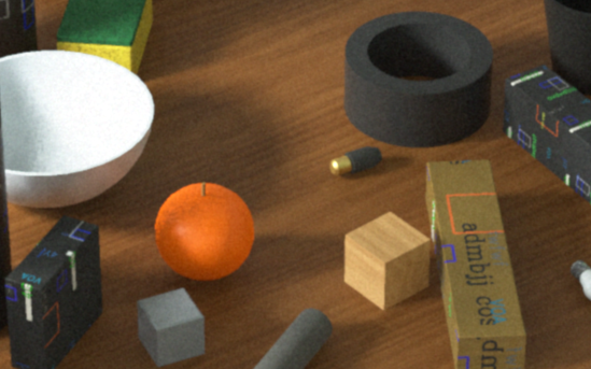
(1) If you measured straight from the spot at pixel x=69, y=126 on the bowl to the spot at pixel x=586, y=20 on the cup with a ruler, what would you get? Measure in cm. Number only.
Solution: 39
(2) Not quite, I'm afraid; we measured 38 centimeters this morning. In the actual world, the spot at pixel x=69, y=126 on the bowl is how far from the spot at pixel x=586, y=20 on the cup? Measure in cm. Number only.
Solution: 38
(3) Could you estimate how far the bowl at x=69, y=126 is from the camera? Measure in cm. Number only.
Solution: 214
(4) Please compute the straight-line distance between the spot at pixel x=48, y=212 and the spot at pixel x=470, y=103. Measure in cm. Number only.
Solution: 31
